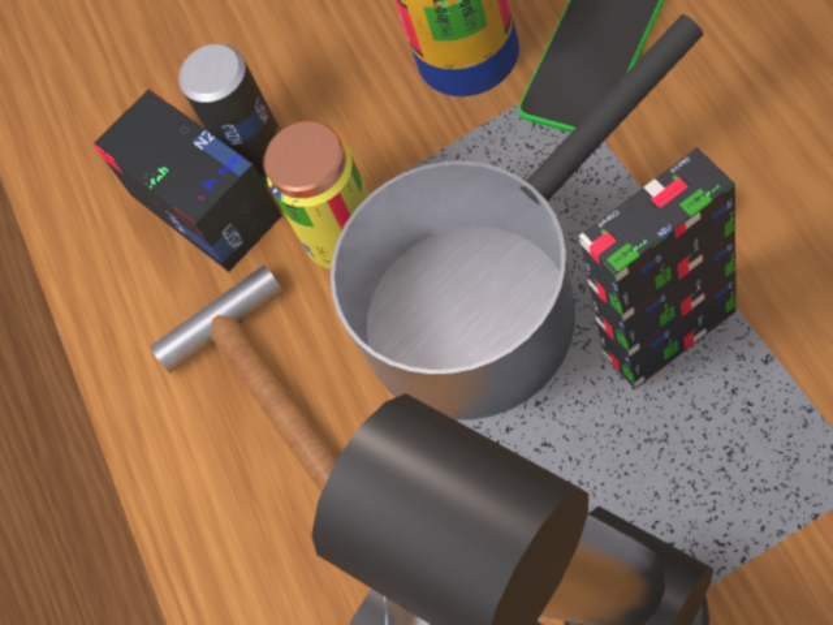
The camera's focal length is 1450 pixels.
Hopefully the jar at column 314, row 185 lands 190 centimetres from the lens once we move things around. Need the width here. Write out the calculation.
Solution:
Distance ~ 106.9 cm
Endpoints: (283, 211), (357, 170)
Span in the image = sqrt((357 - 283)**2 + (211 - 170)**2) = 85 px
Real span = distance * span in the image / focal length = 106.9 * 85 / 1450 = 6.3 cm
